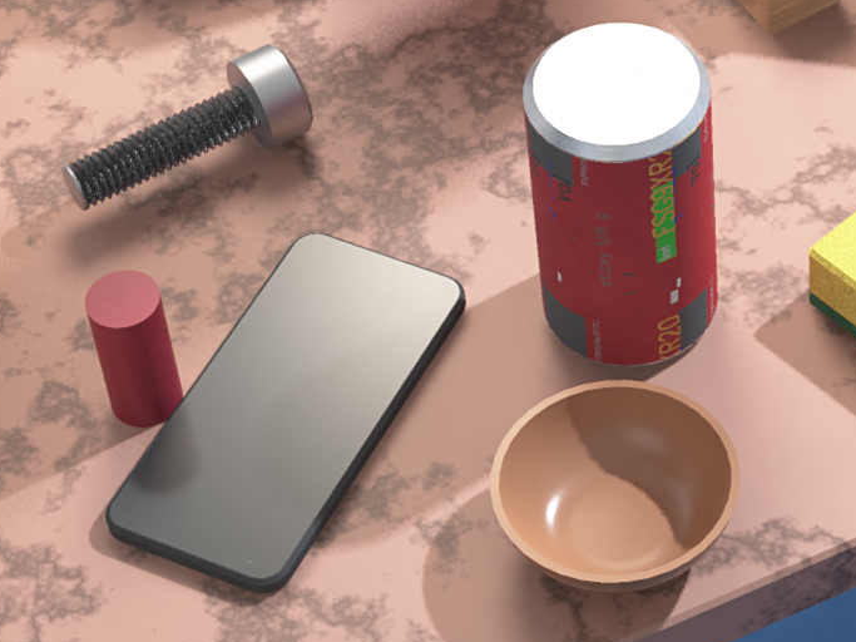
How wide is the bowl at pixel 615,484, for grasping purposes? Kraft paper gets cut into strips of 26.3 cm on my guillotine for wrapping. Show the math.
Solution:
Depth ≈ 114.9 cm
Edges: (490, 485), (738, 485)
Apparent span = 738 − 490 = 248 px
Focal length ≈ 3280 px
Physical span = depth × apparent span / focal length = 114.9 × 248 / 3280 = 8.7 cm
